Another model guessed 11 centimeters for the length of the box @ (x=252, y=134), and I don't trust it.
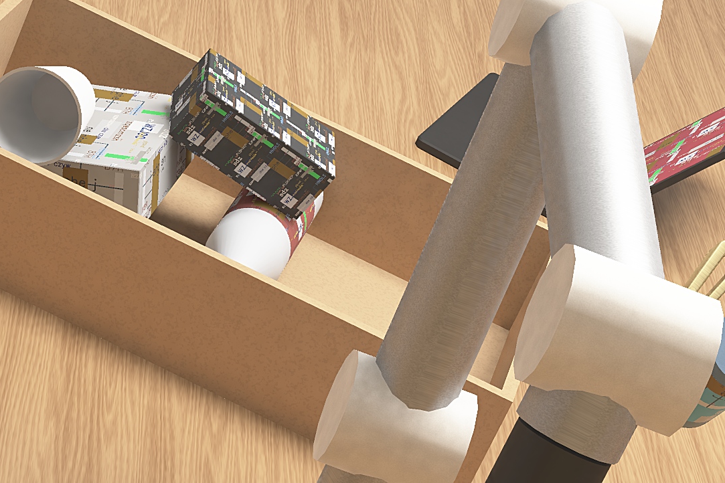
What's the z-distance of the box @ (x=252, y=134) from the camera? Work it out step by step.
Physical span ≈ 17.2 cm
Endpoints: (178, 84), (326, 186)
Span in pixels = sqrt((326 - 178)^2 + (186 - 84)^2) = 180 px
Focal length ≈ 2740 px
Depth = focal length * physical span / span in pixels = 2740 * 17.2 / 180 = 261.8 cm
